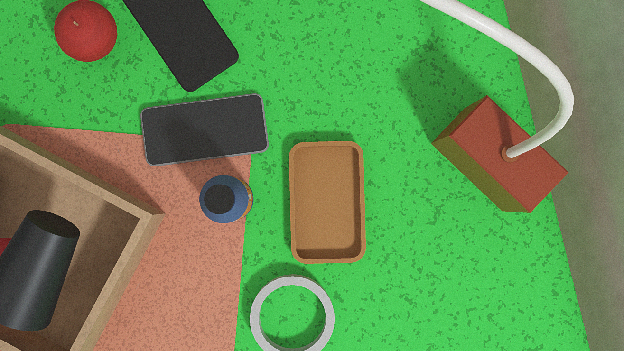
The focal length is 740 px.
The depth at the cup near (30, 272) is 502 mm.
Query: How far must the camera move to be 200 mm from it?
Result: Going by the figure you gave, it's 302 mm.
